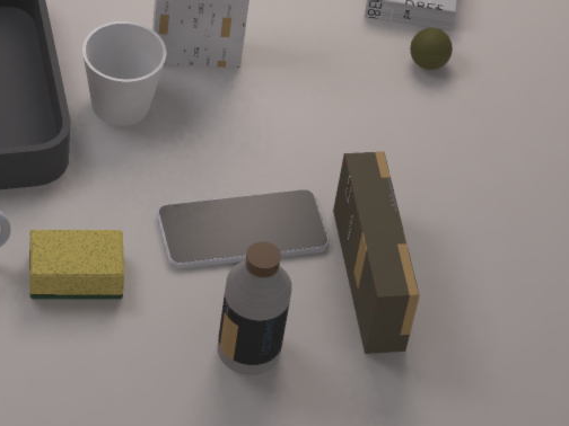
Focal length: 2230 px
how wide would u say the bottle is approx. 0.06 m
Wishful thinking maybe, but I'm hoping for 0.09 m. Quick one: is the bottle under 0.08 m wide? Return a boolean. true
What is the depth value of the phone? approx. 2.12 m
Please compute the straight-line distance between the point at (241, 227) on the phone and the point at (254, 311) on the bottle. approx. 0.19 m
